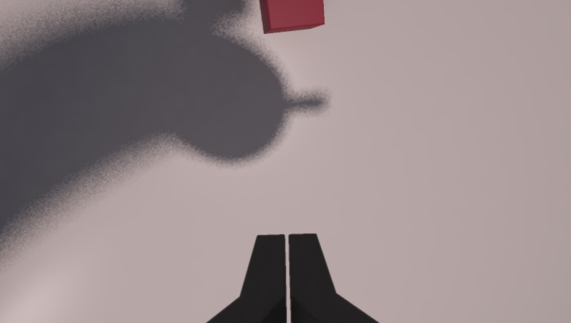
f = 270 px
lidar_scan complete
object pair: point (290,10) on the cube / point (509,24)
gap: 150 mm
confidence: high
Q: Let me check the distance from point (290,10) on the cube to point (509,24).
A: 150 mm
